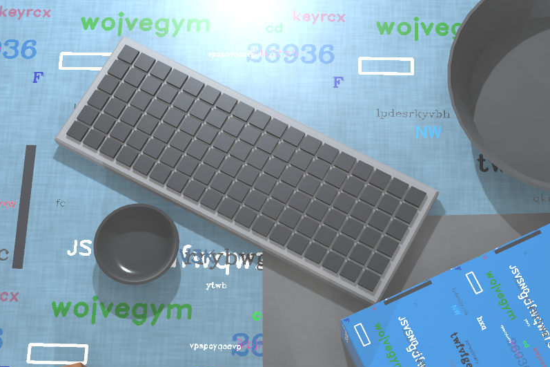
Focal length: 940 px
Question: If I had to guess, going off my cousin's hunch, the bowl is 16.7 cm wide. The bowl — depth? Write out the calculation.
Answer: Physical size: about 8.0 cm
Edge pixels: (94, 244), (179, 244)
Size in pixels = 179 - 94 = 85 px
Depth = focal length * physical size / size in pixels = 940 * 8.0 / 85 = 88.5 cm
